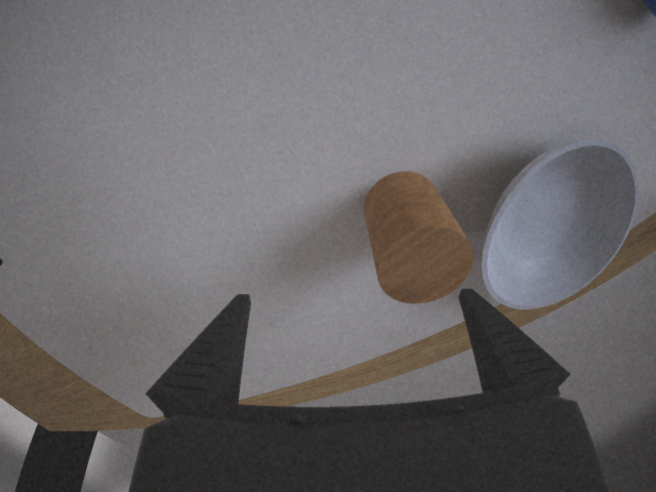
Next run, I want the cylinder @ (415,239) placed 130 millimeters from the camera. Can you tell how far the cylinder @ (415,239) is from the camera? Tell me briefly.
I'd estimate 111 millimeters.

